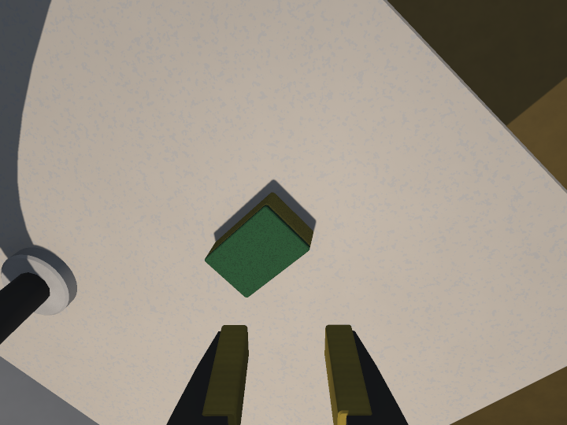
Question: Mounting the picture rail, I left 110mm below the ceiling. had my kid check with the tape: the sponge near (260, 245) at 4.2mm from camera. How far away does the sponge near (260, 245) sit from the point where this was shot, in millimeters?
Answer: 4.2mm can't be right. It looks like about 423mm.

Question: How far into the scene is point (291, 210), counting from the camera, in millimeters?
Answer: 439mm.

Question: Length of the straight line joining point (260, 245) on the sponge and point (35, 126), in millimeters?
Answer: 268mm.

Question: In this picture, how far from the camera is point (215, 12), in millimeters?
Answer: 371mm.

